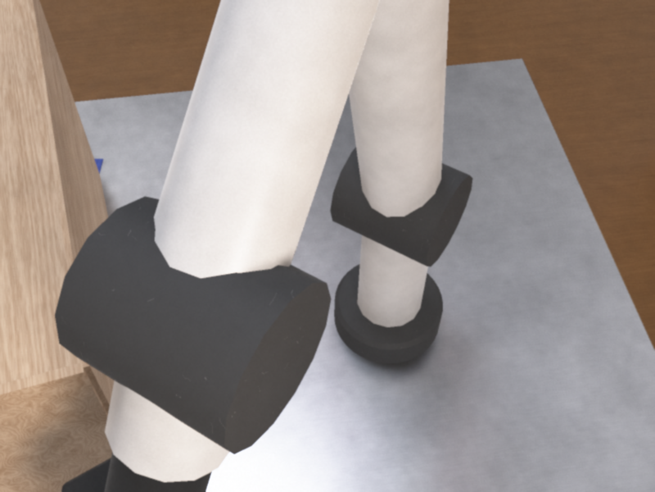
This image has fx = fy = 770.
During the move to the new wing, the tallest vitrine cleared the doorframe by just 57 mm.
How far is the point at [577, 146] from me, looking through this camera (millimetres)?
About 1756 mm
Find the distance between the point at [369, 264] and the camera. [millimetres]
About 664 mm
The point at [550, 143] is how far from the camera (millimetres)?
About 918 mm
